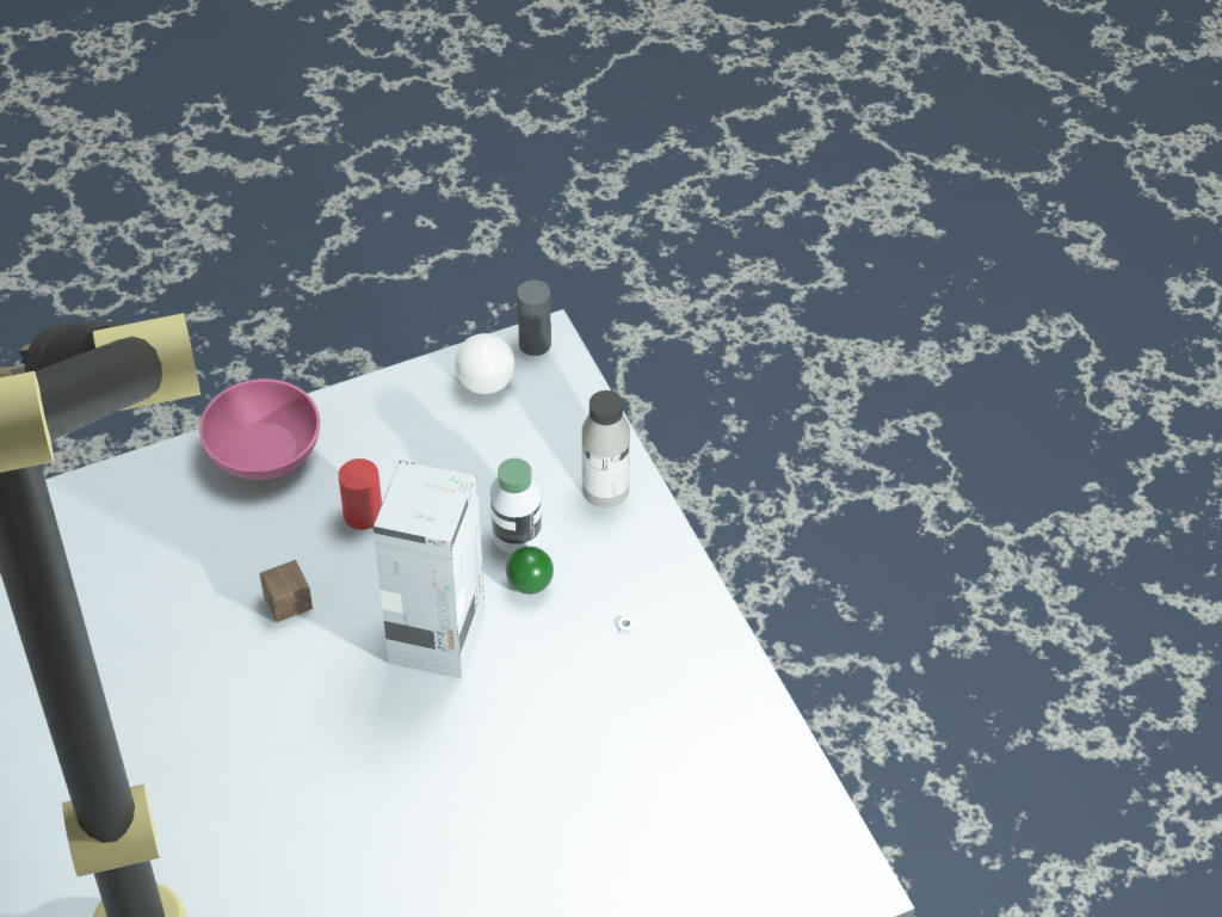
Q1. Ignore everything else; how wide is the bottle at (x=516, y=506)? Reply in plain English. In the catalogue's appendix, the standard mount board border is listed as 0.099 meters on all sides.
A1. Maybe 0.04 meters.

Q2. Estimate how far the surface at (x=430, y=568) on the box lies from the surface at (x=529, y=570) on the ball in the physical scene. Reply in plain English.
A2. About 0.16 meters apart.

